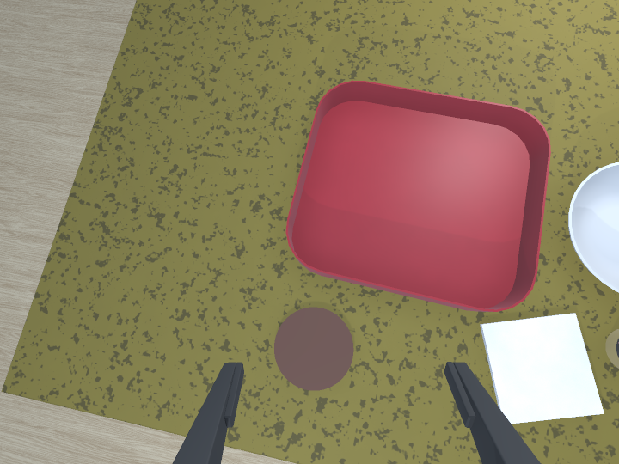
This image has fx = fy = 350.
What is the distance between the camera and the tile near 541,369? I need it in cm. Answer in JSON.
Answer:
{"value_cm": 37.5}
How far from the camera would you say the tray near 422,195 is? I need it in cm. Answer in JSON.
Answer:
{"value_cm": 42.8}
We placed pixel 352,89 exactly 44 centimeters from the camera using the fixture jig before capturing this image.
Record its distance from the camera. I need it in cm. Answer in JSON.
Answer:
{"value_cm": 44}
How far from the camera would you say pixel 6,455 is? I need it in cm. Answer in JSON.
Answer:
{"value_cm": 127}
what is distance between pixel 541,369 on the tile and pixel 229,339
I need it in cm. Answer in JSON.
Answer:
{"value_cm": 34.7}
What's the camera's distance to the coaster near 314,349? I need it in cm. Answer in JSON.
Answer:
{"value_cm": 39.7}
